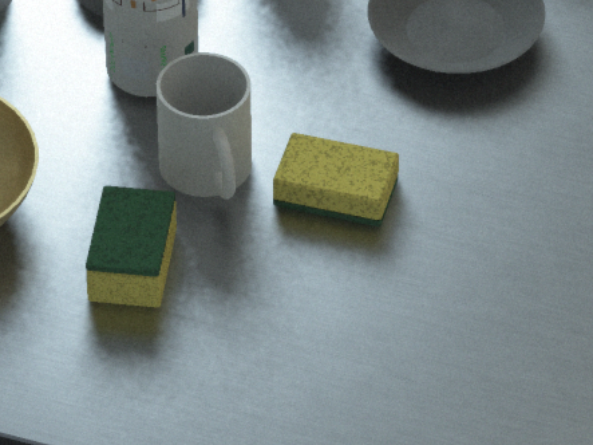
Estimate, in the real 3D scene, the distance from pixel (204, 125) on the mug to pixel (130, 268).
approx. 13 cm
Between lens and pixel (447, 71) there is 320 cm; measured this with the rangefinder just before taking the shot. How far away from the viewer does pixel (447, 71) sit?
320 cm
